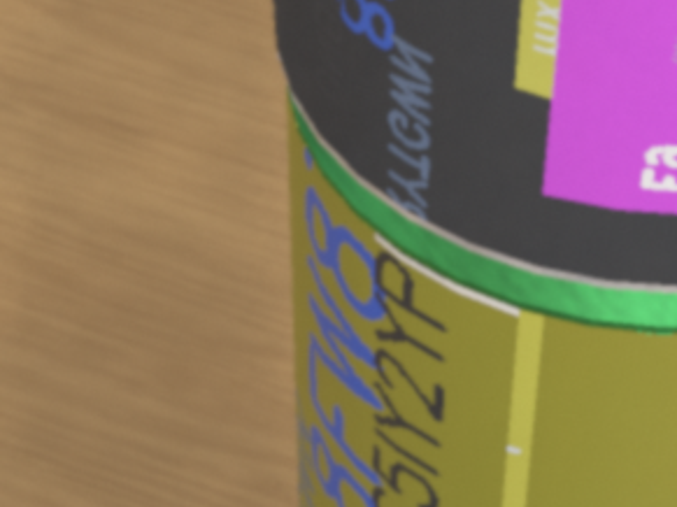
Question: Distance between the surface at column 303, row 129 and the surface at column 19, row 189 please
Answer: 35.4 cm

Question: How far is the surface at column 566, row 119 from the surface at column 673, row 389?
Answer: 3.9 cm

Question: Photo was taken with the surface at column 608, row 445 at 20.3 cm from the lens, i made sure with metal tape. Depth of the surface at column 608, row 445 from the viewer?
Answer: 20.3 cm

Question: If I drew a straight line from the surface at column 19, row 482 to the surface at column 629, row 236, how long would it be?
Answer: 33.1 cm

